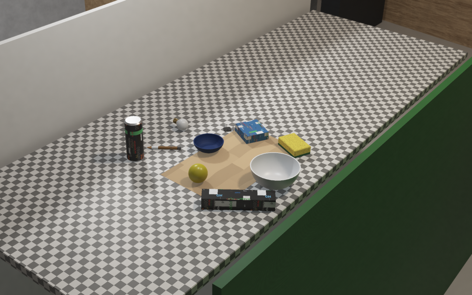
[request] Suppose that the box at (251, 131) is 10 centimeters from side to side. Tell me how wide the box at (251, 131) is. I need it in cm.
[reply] 10 centimeters
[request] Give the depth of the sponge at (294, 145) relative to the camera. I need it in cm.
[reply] Approx. 228 centimeters
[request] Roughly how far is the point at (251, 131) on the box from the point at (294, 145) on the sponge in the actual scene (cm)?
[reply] Approx. 17 centimeters
